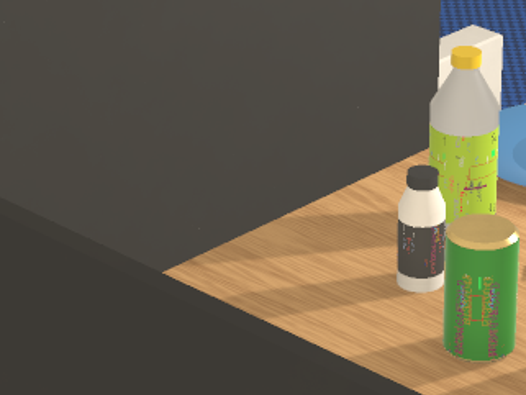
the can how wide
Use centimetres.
It's about 6 centimeters across.
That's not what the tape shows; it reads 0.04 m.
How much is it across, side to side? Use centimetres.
4 centimeters wide.
